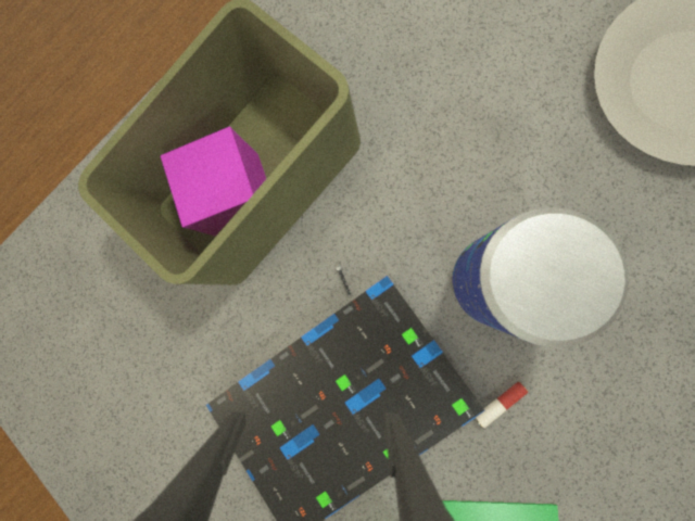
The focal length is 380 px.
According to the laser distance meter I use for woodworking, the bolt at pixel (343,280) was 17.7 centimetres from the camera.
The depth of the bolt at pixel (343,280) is 17.7 centimetres.
